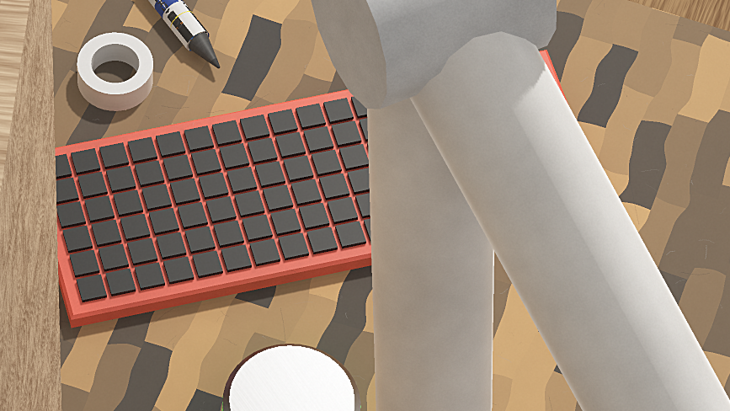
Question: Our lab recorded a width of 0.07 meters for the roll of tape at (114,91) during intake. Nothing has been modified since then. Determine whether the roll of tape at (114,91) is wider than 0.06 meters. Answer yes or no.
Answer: Yes.

